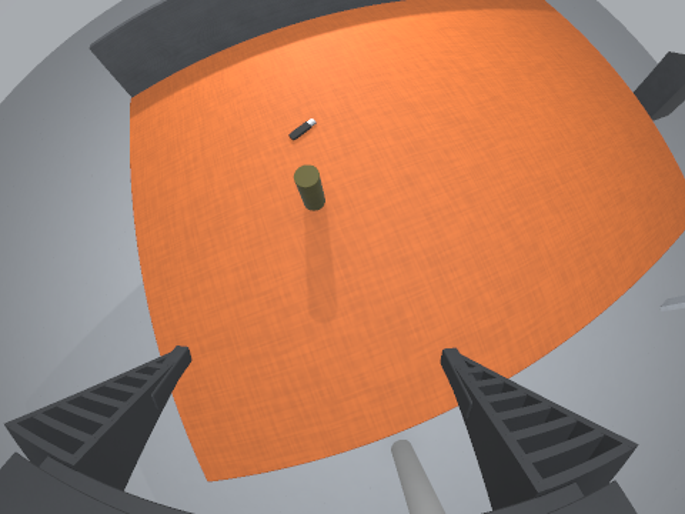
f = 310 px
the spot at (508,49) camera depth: 539 millimeters
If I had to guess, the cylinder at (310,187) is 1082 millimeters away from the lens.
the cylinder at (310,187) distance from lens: 380 millimeters
